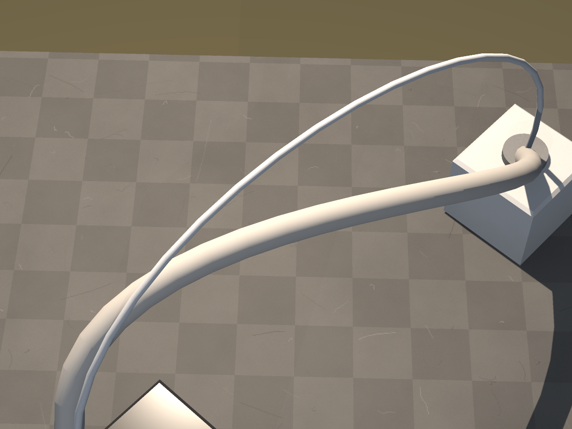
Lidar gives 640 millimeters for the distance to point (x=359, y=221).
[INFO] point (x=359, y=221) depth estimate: 640 millimeters
